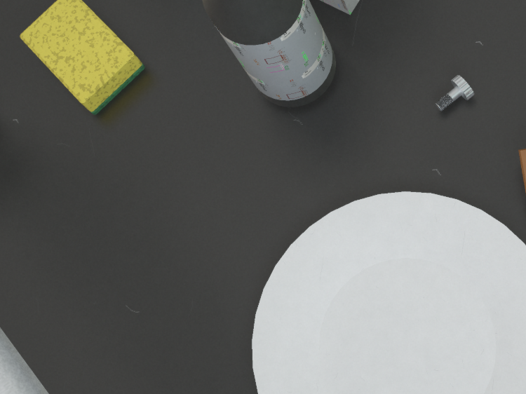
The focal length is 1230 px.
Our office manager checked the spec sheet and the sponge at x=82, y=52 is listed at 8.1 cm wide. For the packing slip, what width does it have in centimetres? 8.1 cm
